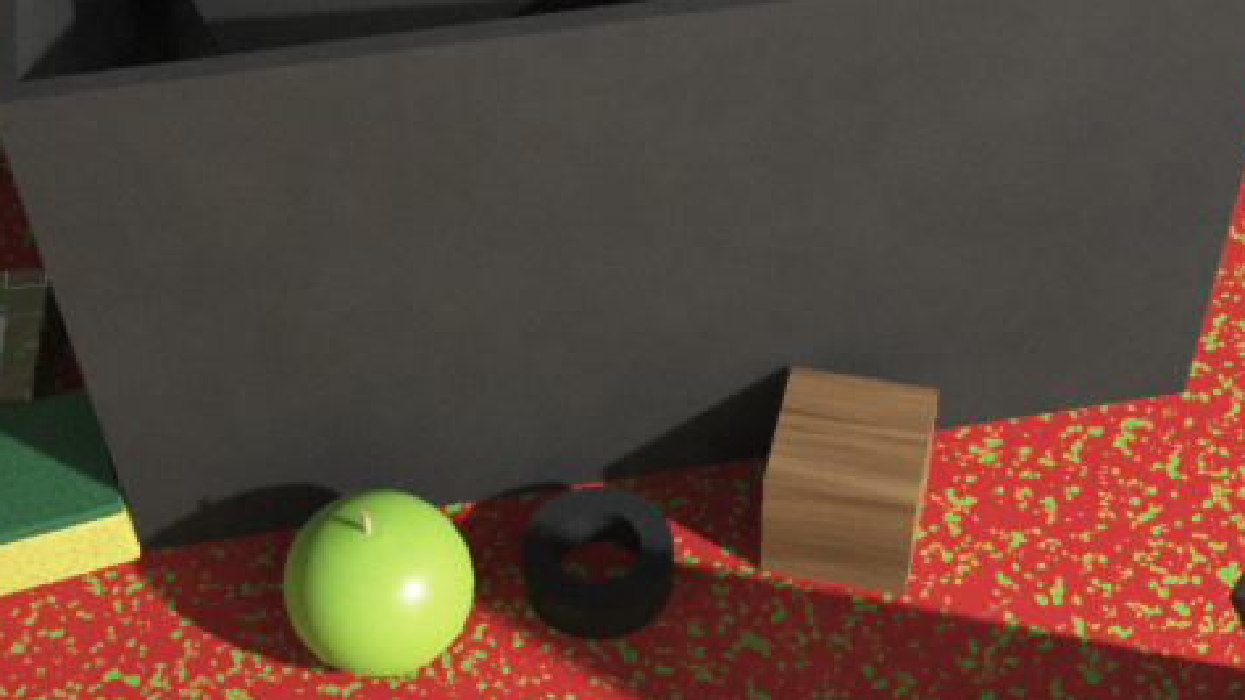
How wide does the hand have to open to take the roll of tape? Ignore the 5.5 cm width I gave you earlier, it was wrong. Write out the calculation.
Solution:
Distance from the camera ≈ 77.6 cm
Edge pixels: (522, 563), (672, 563)
Size in the image = 672 - 522 = 150 px
Focal length ≈ 2180 px
True size = distance from the camera × size in the image / focal length = 77.6 × 150 / 2180 = 5.3 cm
